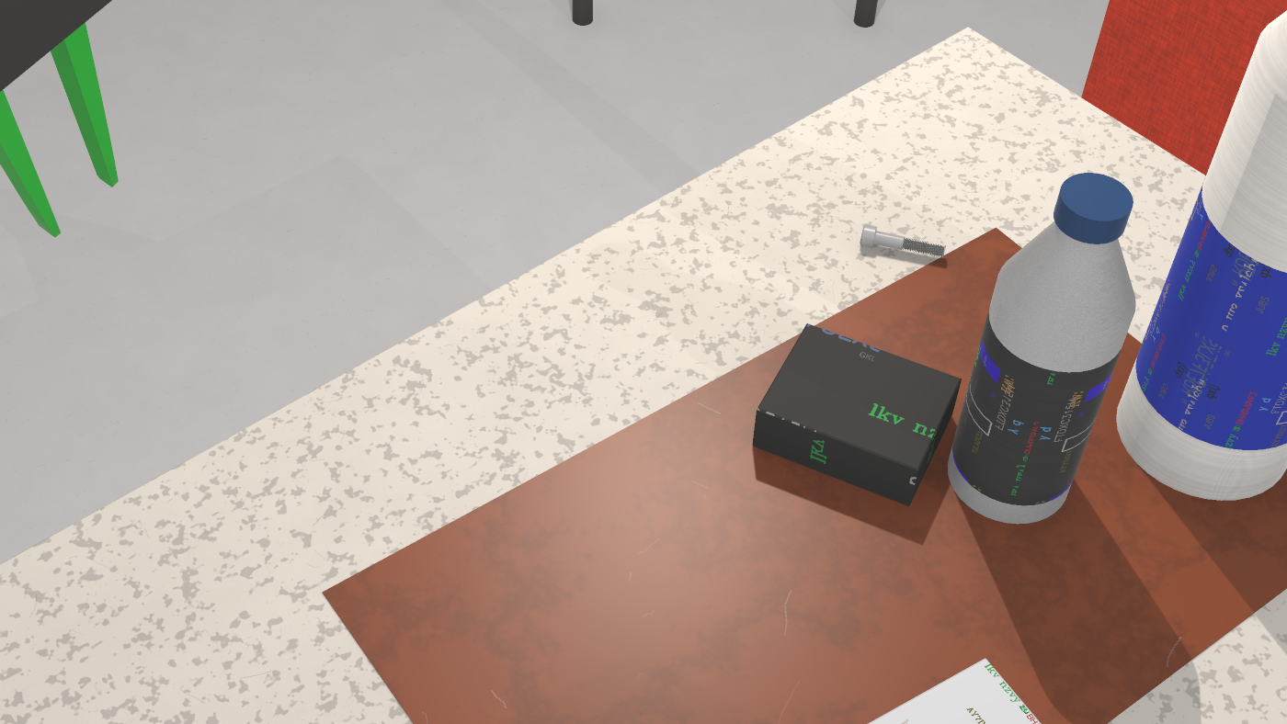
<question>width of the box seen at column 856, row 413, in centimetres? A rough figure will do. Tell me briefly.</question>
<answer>9 centimetres</answer>
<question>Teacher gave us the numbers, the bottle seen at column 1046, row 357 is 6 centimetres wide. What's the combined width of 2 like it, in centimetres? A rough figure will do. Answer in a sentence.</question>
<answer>Going by the figure you gave, it's 12 centimetres.</answer>
